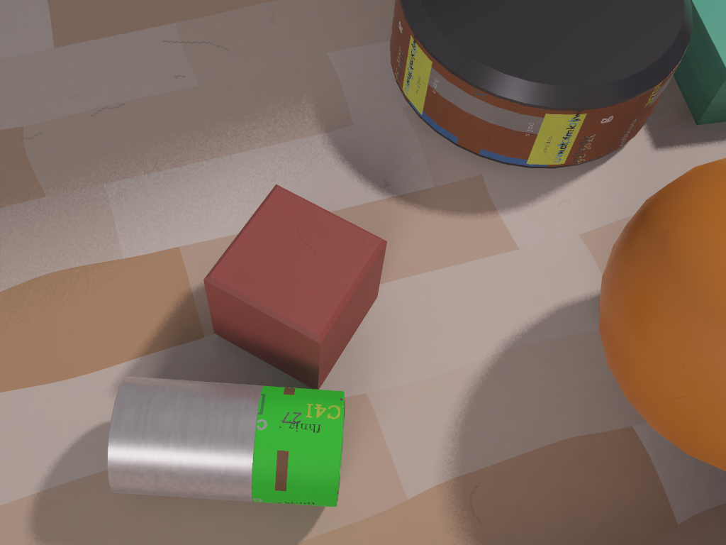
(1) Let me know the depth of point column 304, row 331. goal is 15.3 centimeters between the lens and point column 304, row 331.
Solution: Roughly 19.3 centimeters
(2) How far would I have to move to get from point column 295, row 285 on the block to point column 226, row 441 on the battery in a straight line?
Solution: Roughly 3.8 centimeters
